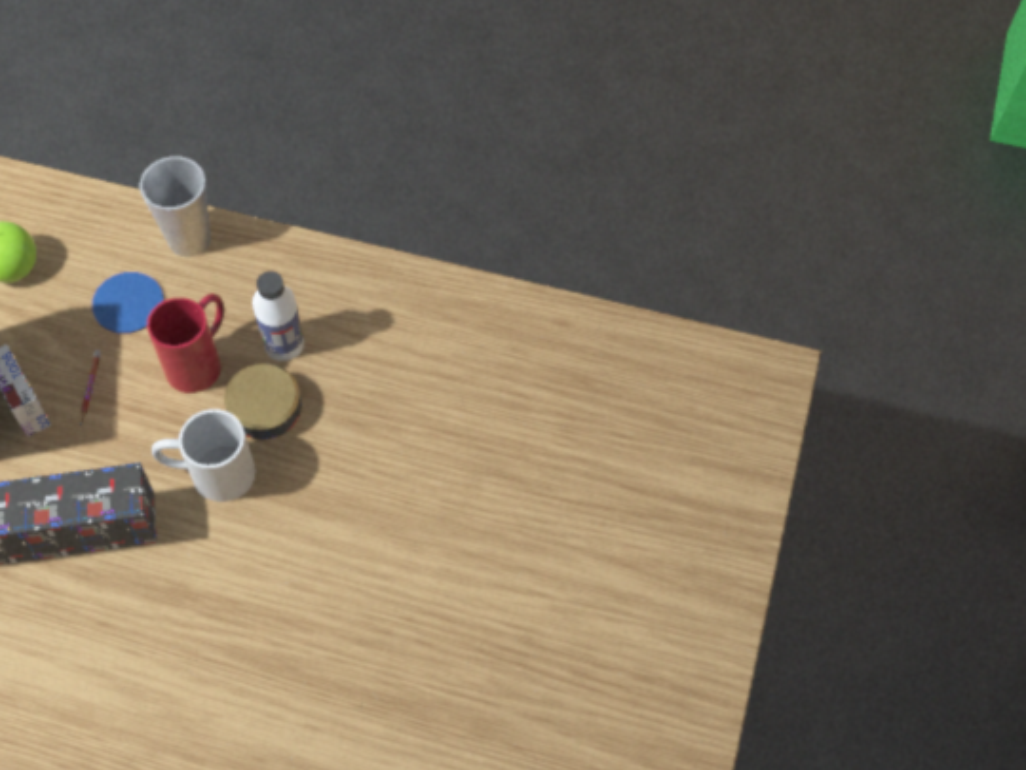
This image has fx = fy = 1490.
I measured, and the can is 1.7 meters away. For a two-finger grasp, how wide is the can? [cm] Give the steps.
Depth ≈ 170.0 cm (as stated)
Opposite edges: (225, 401), (301, 401)
Apparent span = 301 - 225 = 76 px
True span = depth · apparent span / focal length = 170.0 · 76 / 1490 = 8.7 cm
